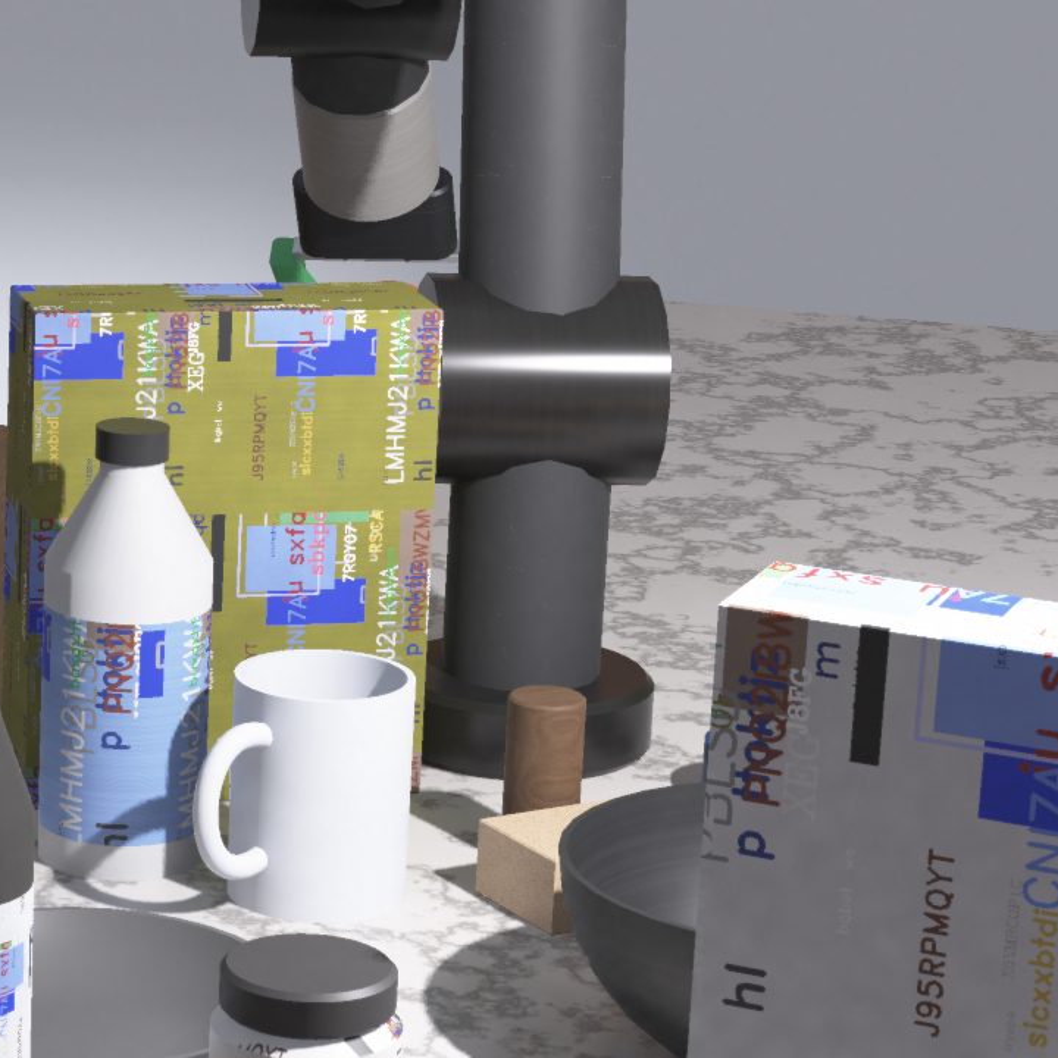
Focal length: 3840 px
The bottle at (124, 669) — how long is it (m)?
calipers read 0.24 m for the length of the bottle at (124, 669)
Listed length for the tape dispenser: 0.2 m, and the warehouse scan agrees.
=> 0.24 m
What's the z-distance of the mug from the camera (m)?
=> About 1.922 m
